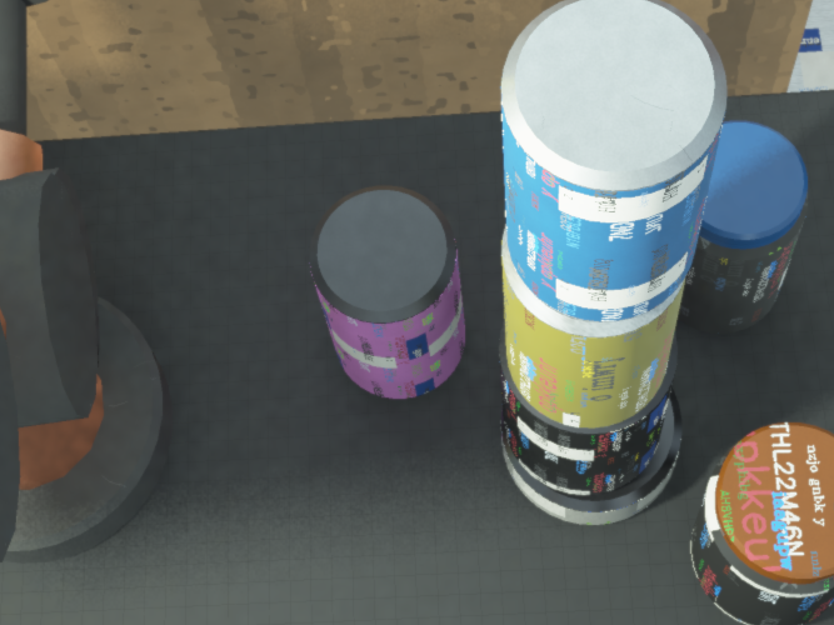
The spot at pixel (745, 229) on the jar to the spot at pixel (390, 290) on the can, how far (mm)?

approximately 157 millimeters

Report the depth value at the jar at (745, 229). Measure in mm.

approximately 778 millimeters

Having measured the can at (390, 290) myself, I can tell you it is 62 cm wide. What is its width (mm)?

62 cm can't be right. It looks like about 62 millimeters.

